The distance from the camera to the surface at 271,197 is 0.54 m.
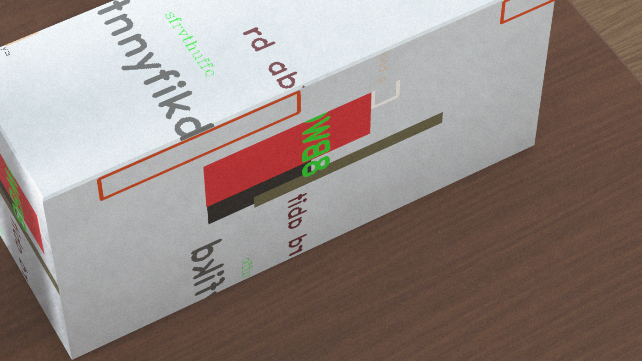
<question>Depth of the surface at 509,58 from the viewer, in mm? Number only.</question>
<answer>550</answer>
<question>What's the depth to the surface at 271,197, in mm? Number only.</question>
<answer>540</answer>
